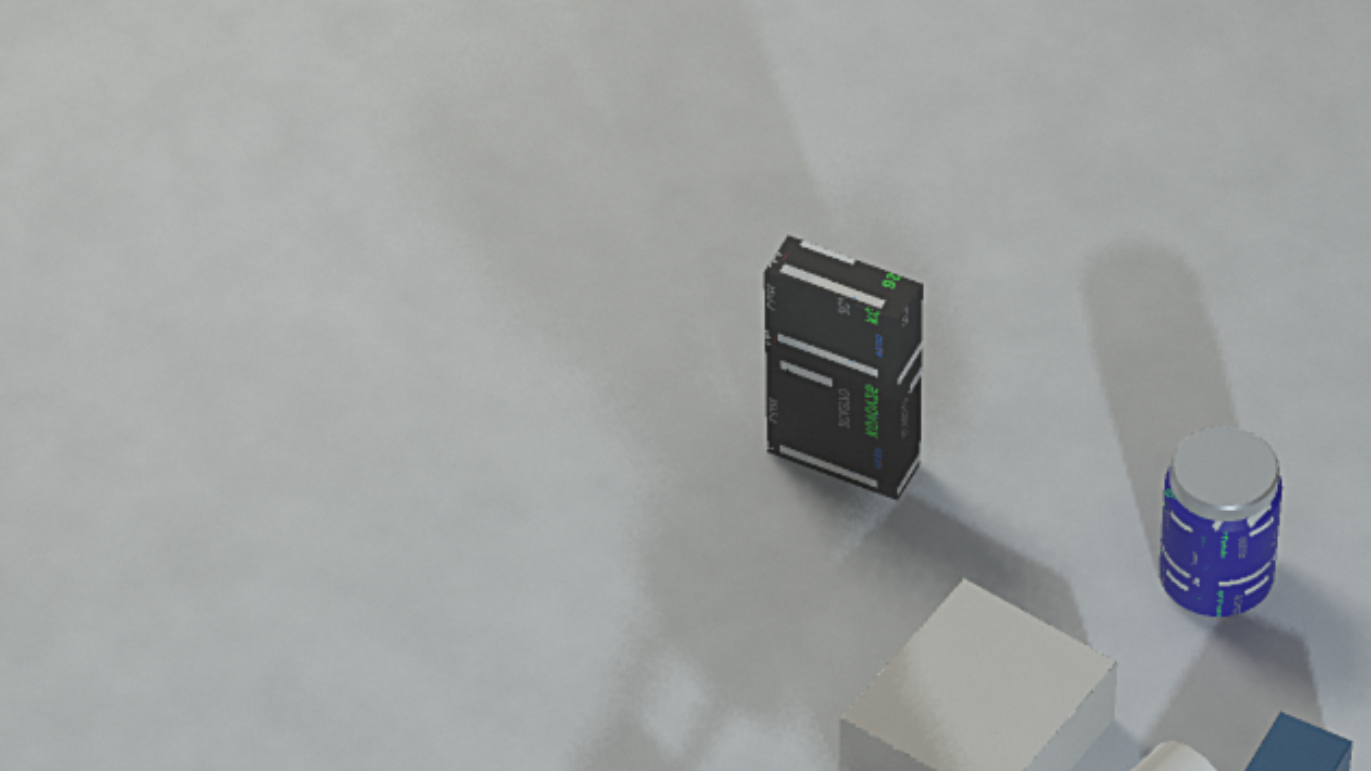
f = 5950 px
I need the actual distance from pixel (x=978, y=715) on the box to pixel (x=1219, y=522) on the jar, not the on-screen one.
~20 centimetres.

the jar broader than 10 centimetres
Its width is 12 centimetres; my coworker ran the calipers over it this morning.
Yes.

